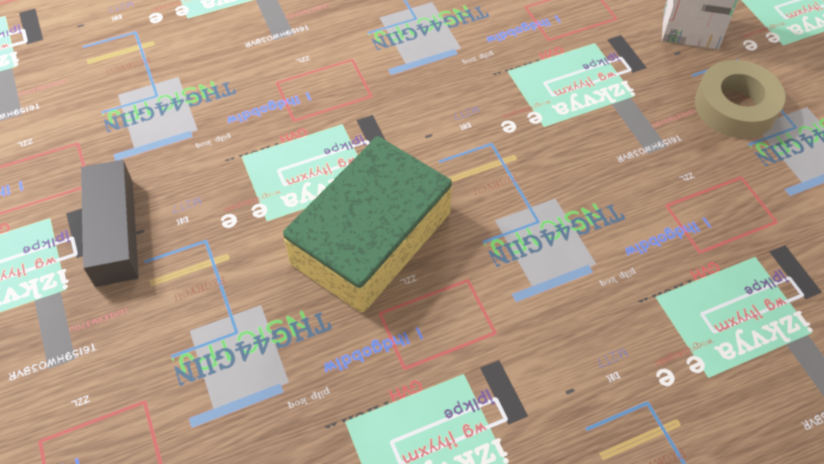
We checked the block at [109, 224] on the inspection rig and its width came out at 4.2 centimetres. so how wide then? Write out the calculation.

Real size ≈ 4.2 cm (from the question)
There's nothing to calculate: the width is 4.2 cm.
